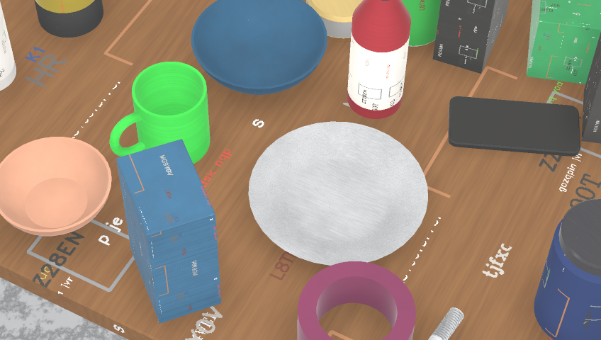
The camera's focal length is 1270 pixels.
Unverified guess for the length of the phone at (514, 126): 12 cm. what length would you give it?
The overall length of the phone at (514, 126) works out to 14 cm.
